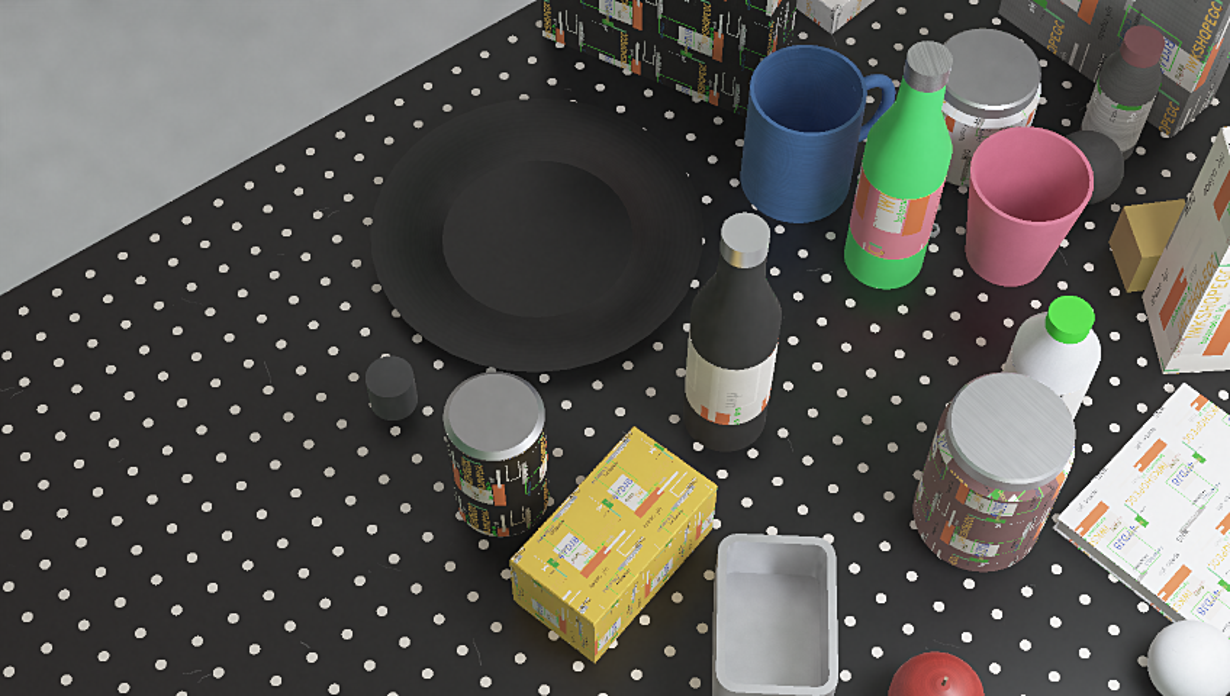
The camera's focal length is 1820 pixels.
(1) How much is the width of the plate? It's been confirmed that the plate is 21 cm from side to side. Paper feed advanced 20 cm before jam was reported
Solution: 21 cm
